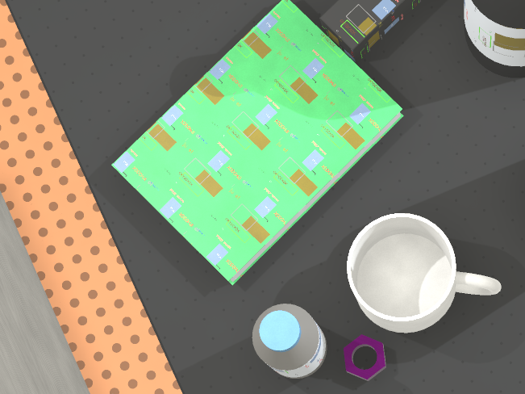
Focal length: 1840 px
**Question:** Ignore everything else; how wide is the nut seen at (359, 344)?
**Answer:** 0.03 meters

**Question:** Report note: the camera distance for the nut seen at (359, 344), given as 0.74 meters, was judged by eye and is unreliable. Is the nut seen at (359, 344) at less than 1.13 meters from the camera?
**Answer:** nope

